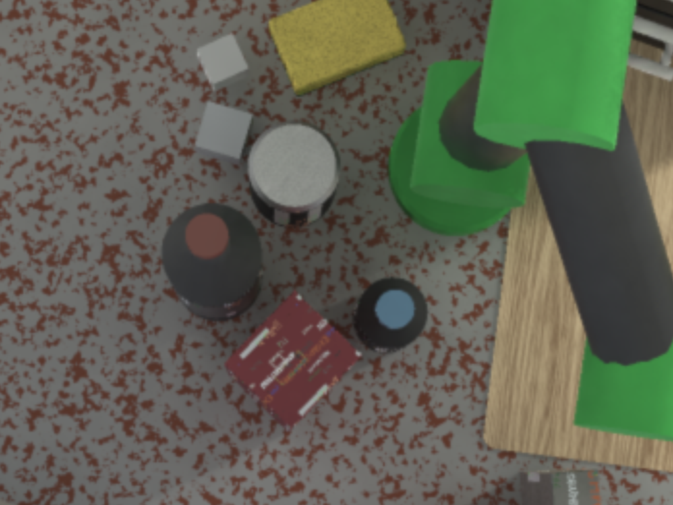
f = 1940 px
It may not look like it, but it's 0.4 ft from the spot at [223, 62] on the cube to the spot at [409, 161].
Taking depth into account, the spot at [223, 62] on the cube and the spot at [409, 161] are 0.4 ft apart.
